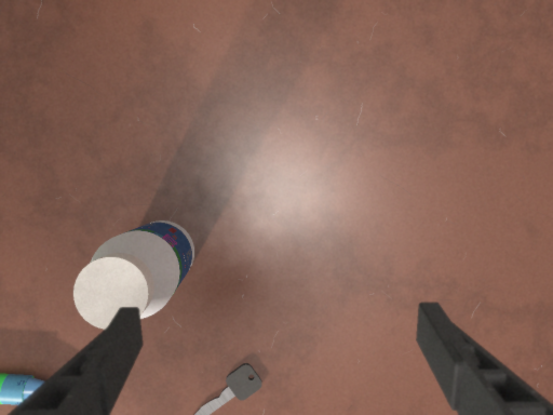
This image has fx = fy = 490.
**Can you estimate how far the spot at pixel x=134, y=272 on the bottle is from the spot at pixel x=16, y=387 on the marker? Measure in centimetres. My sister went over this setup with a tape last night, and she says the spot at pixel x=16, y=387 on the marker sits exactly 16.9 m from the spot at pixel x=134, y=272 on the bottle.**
It looks closer to 16.9 cm, so I'd double-check that 16.9 m.

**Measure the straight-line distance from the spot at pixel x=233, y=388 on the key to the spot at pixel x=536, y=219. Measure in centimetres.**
Approx. 23.6 cm

